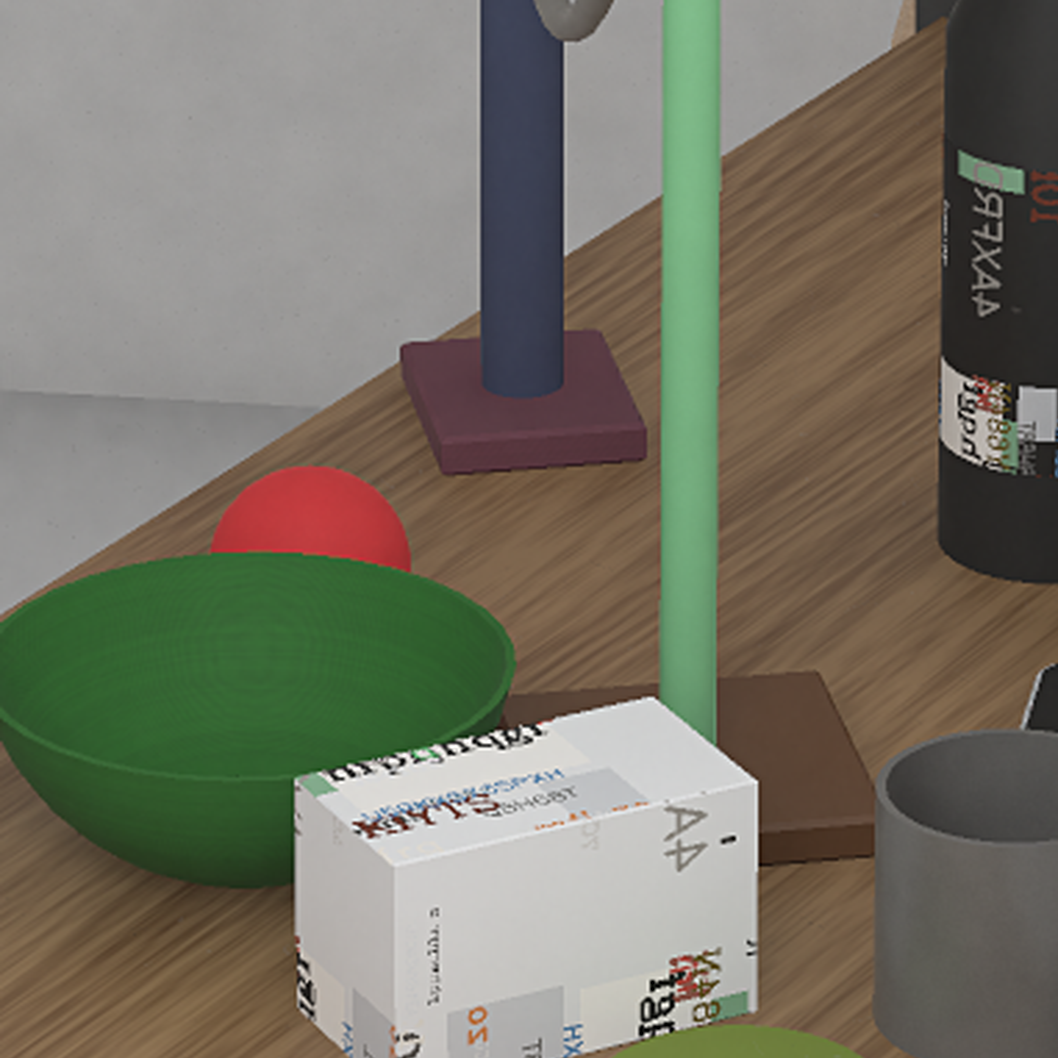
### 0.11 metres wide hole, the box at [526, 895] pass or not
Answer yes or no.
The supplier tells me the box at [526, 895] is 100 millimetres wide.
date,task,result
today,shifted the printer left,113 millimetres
Yes

